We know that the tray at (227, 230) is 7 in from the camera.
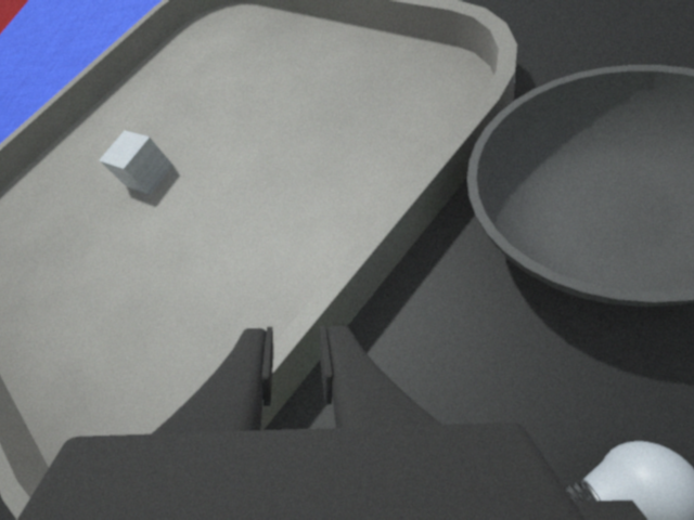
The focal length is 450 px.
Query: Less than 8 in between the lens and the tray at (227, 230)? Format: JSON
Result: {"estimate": true}
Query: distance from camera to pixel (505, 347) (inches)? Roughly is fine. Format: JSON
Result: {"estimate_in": 5}
